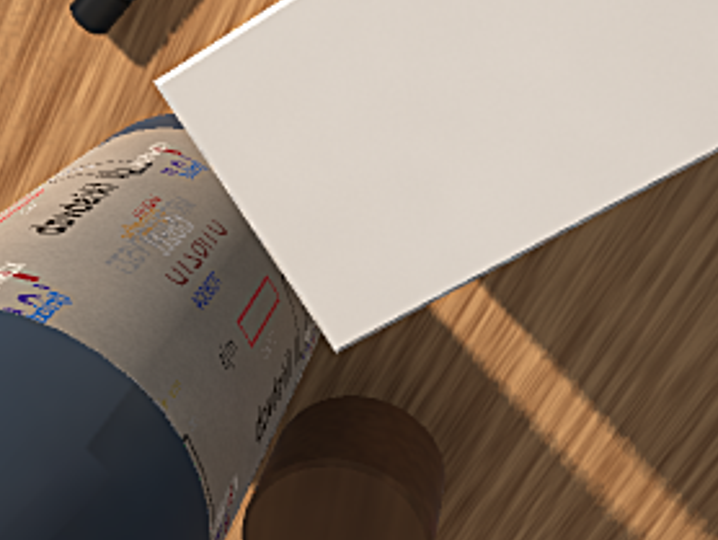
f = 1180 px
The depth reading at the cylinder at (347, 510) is 26 cm.
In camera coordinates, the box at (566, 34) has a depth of 16 cm.
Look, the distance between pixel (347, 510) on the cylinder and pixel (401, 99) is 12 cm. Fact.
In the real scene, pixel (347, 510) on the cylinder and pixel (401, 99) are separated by 12 cm, point to point.
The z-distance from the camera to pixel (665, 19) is 17 cm.
